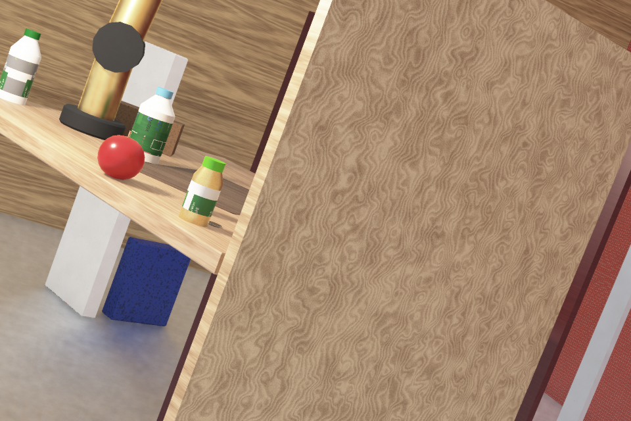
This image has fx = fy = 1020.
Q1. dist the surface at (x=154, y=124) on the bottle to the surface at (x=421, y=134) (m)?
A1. about 0.62 m

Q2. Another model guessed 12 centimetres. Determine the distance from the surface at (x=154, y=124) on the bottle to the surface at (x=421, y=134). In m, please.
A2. about 0.62 m

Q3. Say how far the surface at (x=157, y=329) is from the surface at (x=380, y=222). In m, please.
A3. about 2.31 m

